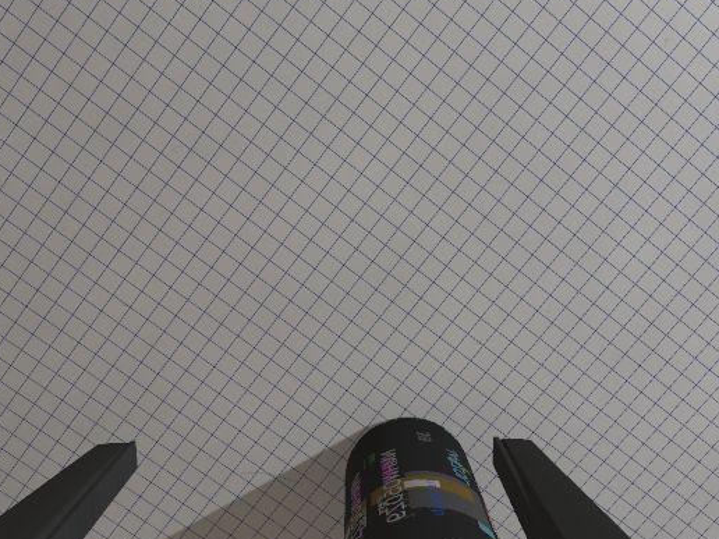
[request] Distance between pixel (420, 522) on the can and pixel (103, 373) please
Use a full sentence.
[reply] The 3D distance between pixel (420, 522) on the can and pixel (103, 373) comes to 14.9 centimetres.
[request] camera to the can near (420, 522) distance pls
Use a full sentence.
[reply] The can near (420, 522) has a depth from the camera of 17.7 centimetres.
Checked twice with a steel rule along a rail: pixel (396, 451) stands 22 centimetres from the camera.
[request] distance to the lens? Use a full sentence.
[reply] The camera sees pixel (396, 451) at a depth of 22 centimetres.
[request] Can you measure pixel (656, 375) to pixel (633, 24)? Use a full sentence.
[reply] The Euclidean distance from pixel (656, 375) to pixel (633, 24) measures 14.2 centimetres.
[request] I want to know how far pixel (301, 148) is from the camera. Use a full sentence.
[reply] Seen from the camera, pixel (301, 148) lies at a depth of 23.4 centimetres.
